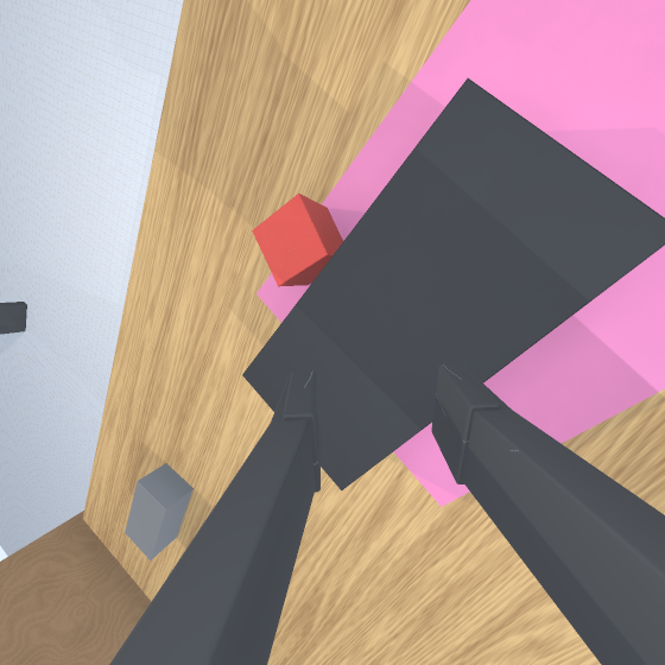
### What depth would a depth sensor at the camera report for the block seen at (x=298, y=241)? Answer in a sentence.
The range from the camera to the block seen at (x=298, y=241) is 186 millimetres.

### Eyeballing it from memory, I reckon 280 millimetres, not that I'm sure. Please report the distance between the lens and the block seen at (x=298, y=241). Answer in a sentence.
The depth at the block seen at (x=298, y=241) is 186 millimetres.

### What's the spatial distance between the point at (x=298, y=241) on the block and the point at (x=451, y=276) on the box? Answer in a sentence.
The segment joining the point at (x=298, y=241) on the block and the point at (x=451, y=276) on the box has a length of 96 millimetres.

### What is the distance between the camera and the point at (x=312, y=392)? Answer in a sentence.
Along the camera's viewing axis, the point at (x=312, y=392) is 77 millimetres out.

